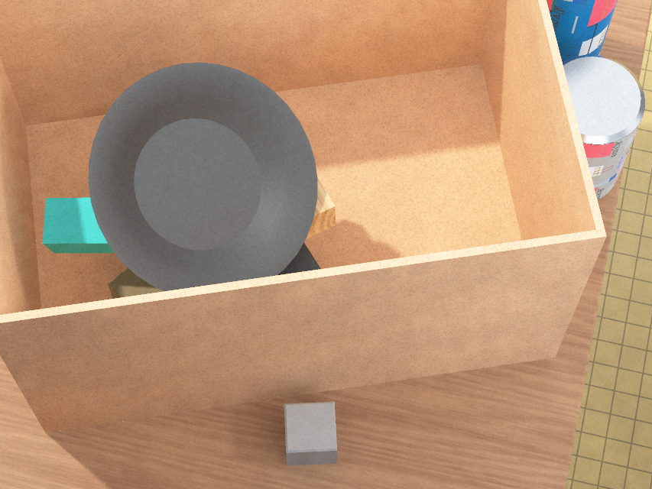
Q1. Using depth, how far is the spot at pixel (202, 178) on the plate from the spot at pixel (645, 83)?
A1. Approximately 1.158 metres.

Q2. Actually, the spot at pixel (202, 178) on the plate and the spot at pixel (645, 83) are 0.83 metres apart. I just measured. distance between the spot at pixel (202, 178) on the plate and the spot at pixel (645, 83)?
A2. You said it's 0.83 metres.

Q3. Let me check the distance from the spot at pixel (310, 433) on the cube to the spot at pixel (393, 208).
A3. I get 0.146 metres.

